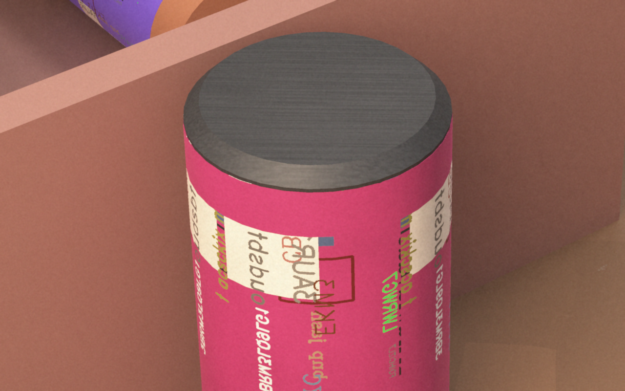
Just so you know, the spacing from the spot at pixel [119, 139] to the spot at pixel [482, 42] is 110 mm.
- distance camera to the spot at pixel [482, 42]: 606 mm
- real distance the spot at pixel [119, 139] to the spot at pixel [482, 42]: 110 mm
